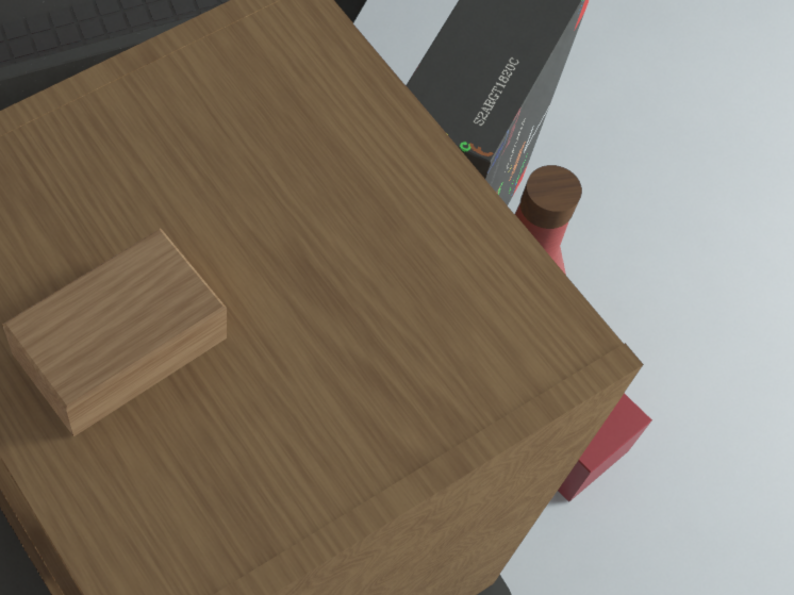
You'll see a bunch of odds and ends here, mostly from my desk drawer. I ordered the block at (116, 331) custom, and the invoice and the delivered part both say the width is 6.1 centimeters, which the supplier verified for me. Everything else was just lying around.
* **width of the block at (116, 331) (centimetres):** 6.1
